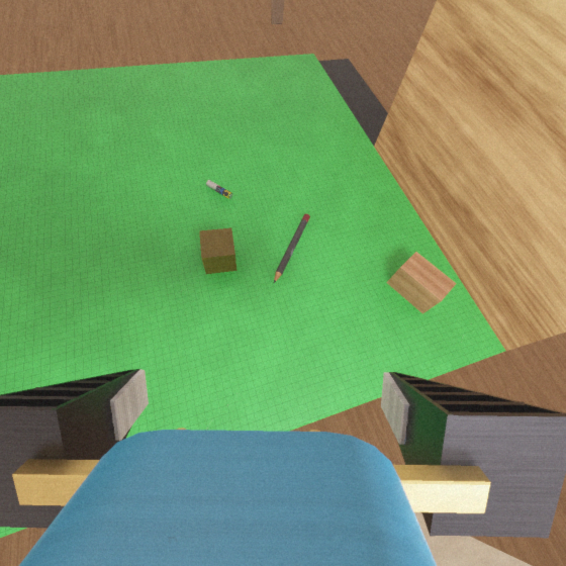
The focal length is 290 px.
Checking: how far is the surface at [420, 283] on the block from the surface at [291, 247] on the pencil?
Looks like 17.4 centimetres.

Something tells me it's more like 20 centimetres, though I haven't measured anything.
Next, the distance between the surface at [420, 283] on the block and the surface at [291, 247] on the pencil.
Straight line: 17.4 centimetres.

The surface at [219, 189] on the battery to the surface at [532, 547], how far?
That's roughly 162 centimetres.

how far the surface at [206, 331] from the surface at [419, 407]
I get 29.5 centimetres.

